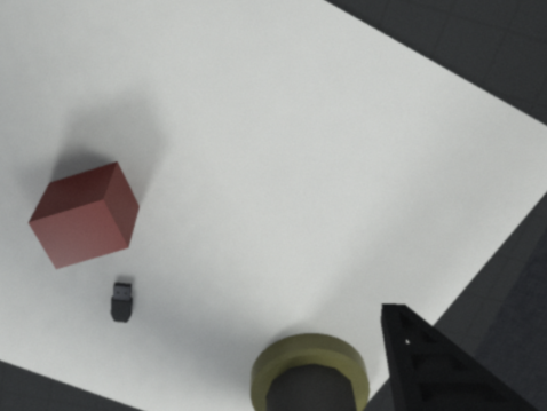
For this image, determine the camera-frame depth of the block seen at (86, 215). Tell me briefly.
The camera is 0.391 m from the block seen at (86, 215).
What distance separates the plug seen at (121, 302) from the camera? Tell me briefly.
About 0.475 m from the camera.
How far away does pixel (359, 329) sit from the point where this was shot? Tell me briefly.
0.503 m from the camera.
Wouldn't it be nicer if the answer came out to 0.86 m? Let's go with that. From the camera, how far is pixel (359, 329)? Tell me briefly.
0.503 m.
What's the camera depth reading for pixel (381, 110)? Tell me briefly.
0.417 m.
